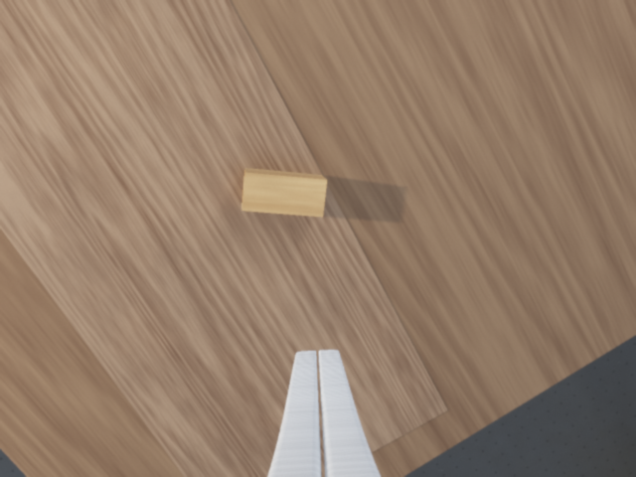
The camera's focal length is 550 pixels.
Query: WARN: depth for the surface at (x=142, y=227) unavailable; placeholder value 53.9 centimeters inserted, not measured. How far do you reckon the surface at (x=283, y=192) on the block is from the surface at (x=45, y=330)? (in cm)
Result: About 20.6 centimeters, straight-line.
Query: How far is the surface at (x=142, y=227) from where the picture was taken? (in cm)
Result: It's about 39.5 centimeters away.
